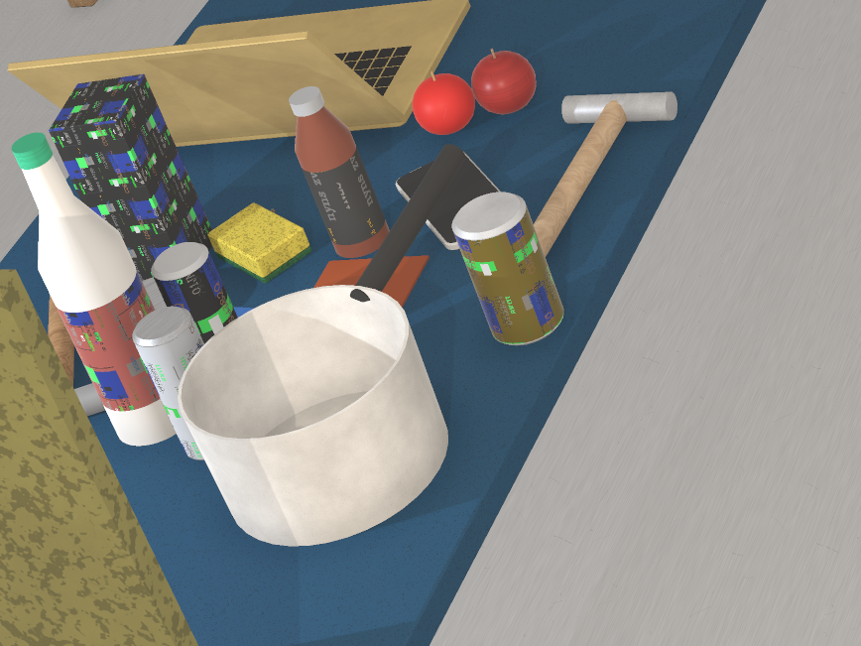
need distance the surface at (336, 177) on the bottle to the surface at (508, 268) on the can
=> 0.27 m.
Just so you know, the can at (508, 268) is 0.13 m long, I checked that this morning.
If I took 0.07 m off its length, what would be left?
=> 0.06 m.
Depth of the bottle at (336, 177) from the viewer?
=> 2.44 m.
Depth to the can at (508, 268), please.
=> 2.24 m.
